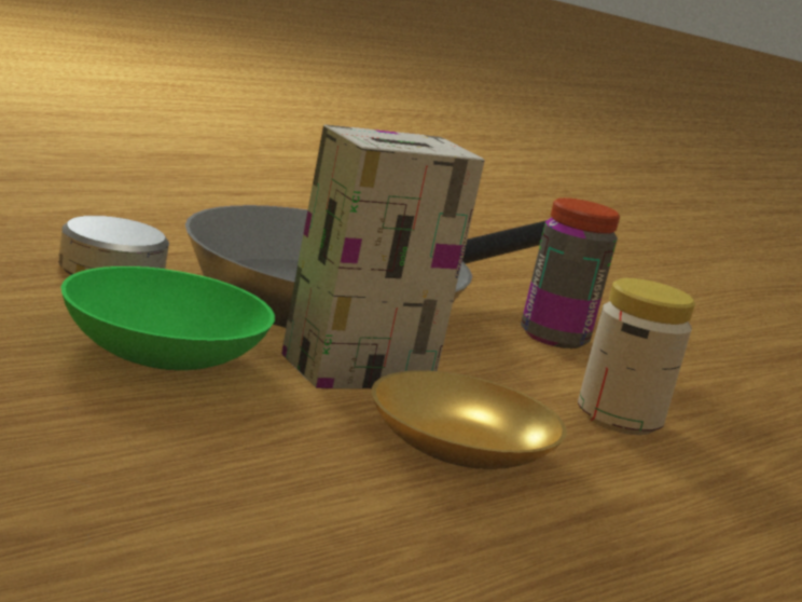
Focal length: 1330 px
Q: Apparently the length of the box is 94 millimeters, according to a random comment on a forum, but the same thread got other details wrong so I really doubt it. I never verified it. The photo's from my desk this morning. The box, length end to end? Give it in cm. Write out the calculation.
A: Depth: about 91.5 cm
Edge pixels: (359, 387), (405, 133)
Span in the image = sqrt((405 - 359)^2 + (387 - 133)^2) = 258 px
Physical span = depth * span in the image / focal length = 91.5 * 258 / 1330 = 17.7 cm
